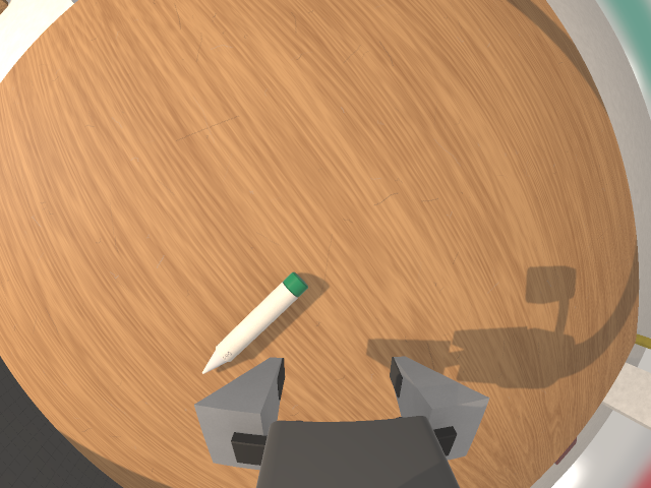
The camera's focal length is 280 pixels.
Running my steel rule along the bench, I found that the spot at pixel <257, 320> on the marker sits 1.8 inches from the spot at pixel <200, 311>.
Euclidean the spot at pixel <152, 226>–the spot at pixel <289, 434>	6.6 inches
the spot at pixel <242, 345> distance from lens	7 inches
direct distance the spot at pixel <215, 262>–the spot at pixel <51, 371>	8.8 inches
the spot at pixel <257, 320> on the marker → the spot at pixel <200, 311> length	1.8 inches
